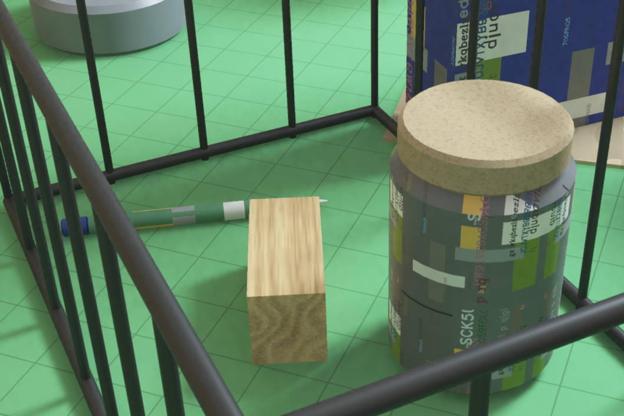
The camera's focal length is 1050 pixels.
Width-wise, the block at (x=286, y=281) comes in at 3.1 cm.
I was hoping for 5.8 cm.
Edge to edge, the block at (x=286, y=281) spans 3.1 cm.
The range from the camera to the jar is 37.5 cm.
